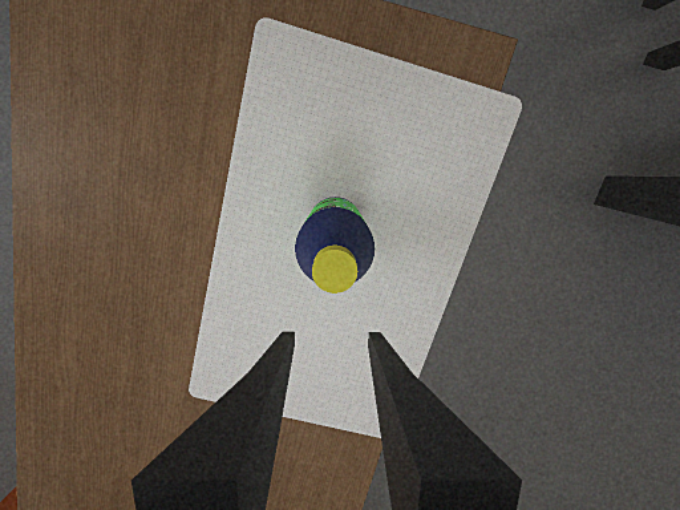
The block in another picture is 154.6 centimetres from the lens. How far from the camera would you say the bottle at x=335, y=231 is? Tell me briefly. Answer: Looks like 23.8 centimetres.
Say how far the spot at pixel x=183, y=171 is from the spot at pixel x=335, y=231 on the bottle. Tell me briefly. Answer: About 25.5 centimetres, straight-line.
